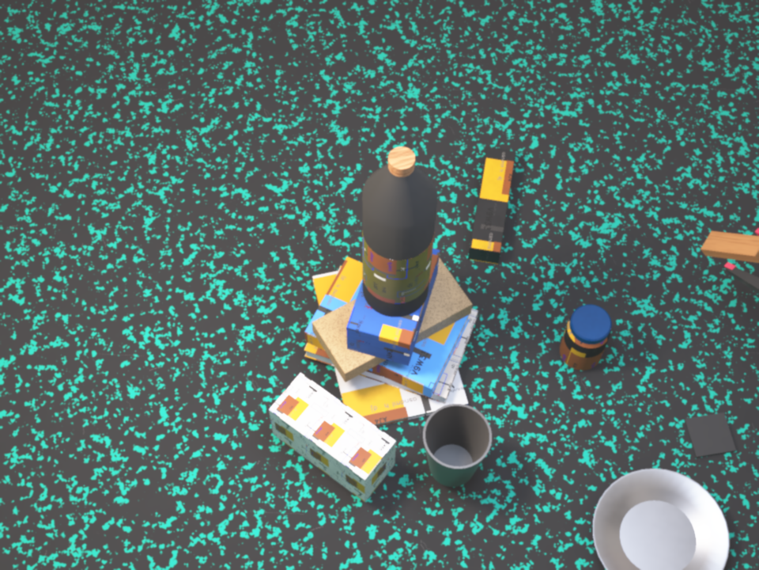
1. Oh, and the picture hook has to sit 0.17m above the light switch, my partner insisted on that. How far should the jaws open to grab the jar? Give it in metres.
0.06m
